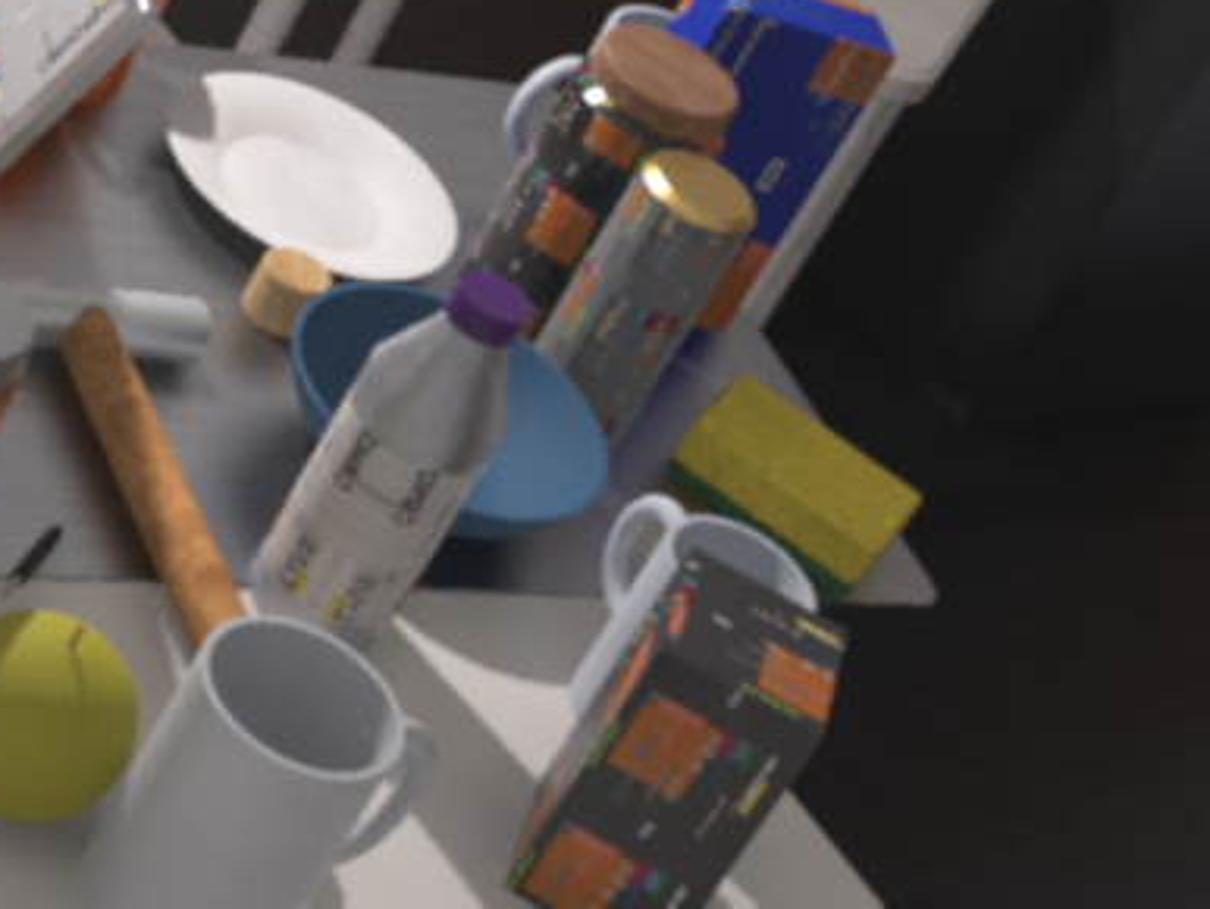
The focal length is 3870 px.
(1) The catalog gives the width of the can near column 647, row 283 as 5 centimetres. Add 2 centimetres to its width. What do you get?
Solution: 7 centimetres.
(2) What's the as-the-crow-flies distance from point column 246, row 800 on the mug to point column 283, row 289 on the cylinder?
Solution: 39 centimetres.
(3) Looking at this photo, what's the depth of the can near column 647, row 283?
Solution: 158 centimetres.
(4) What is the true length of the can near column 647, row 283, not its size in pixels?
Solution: 11 centimetres.
